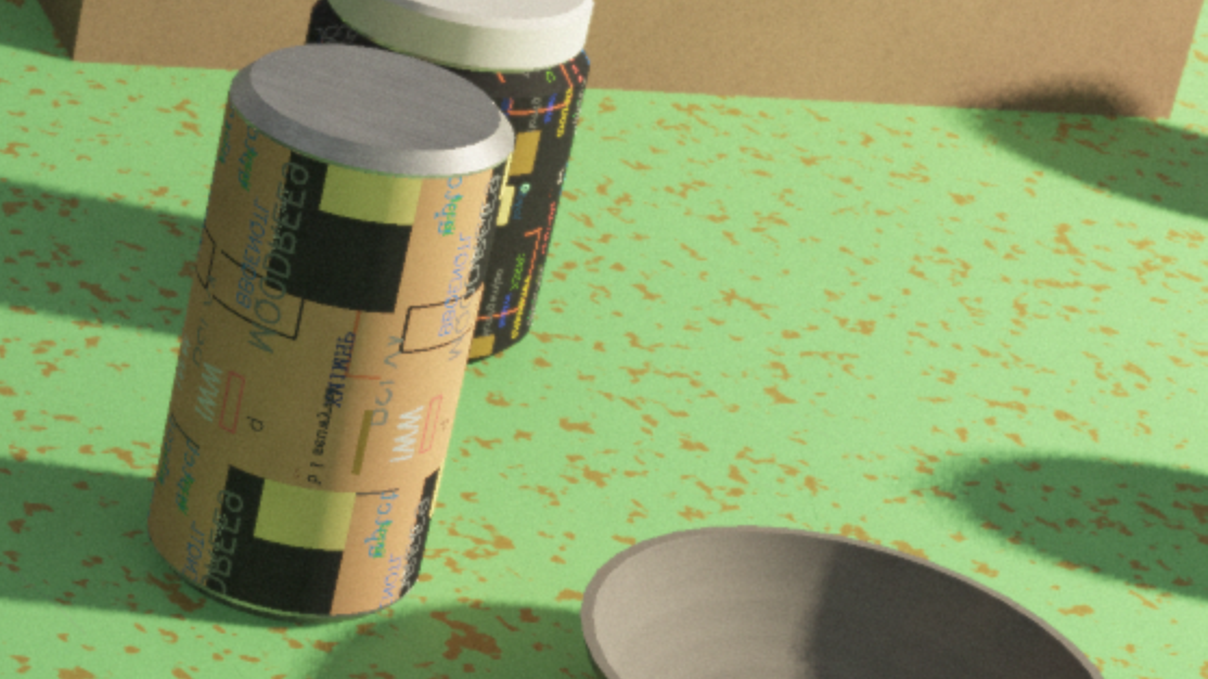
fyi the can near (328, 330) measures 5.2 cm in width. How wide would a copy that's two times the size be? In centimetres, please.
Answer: That would be 10.4 cm.
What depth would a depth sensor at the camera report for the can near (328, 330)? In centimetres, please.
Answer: 73 cm from the camera.
